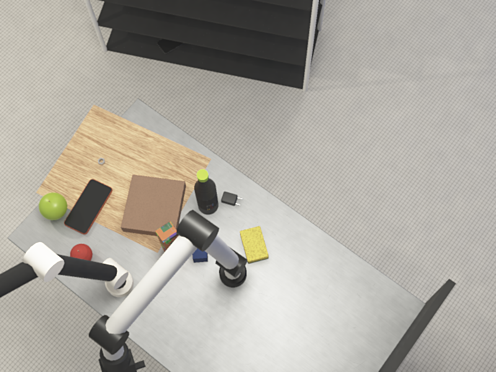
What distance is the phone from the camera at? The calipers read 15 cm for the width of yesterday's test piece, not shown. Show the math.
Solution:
Actual size ≈ 7.5 cm
Edge pixels: (77, 200), (99, 212)
Apparent size = √((99 - 77)² + (212 - 200)²) = 25 px
Focal length ≈ 720 px
Depth = focal length × actual size / apparent size = 720 × 7.5 / 25 = 216.0 cm
